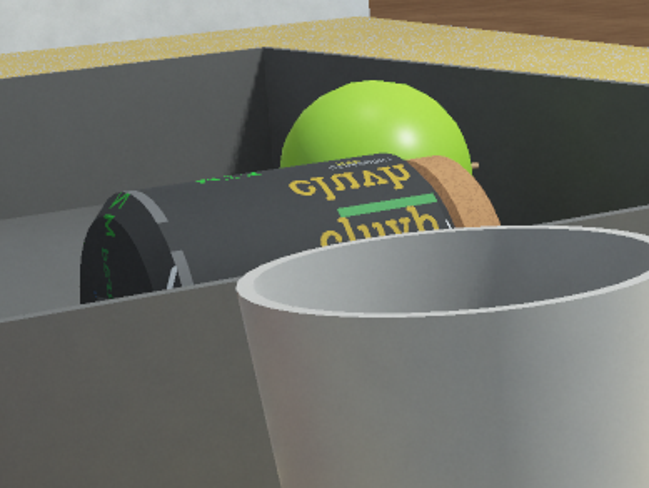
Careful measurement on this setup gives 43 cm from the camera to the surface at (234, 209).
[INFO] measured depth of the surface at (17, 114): 79.5 cm
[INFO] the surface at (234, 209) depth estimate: 43 cm
